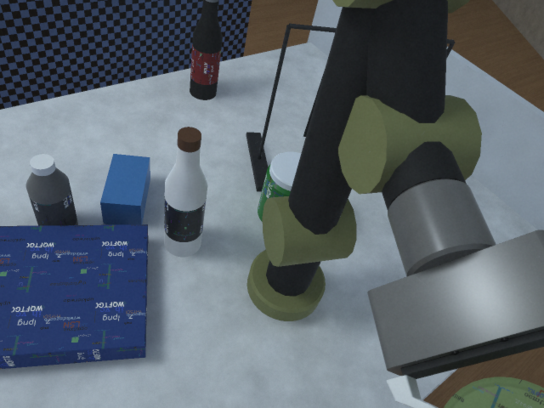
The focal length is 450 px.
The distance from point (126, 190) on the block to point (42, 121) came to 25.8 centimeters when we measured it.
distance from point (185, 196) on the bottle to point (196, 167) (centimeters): 4.1
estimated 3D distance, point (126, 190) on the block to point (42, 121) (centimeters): 25.8
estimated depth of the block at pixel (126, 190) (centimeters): 64.9
